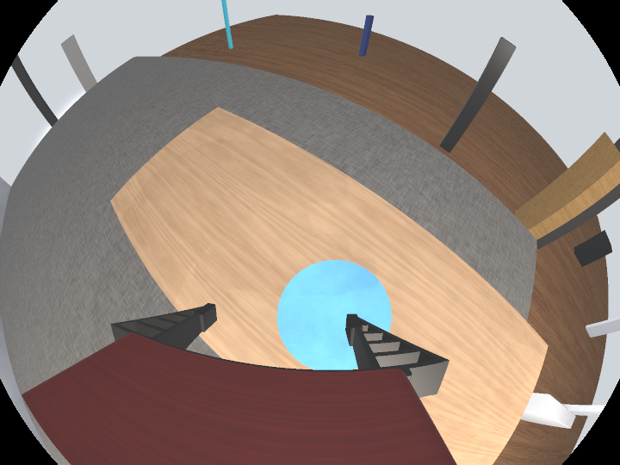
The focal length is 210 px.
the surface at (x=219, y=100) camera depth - 10.7 inches
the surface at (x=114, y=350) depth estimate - 1.5 inches
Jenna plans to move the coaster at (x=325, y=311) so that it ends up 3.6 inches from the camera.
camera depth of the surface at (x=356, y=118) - 10.1 inches
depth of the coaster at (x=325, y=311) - 6.2 inches
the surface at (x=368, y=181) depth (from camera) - 8.4 inches
